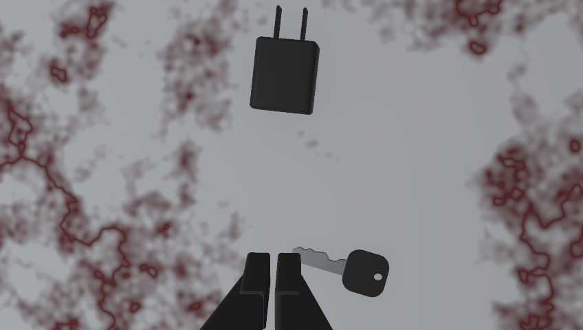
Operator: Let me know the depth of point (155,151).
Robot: 28.1 cm
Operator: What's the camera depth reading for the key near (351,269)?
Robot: 26.7 cm
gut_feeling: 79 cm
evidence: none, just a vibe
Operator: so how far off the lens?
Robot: 26.7 cm
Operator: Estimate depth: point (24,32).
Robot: 28.8 cm
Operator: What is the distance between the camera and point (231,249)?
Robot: 27.8 cm
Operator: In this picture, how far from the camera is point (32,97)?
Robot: 29 cm
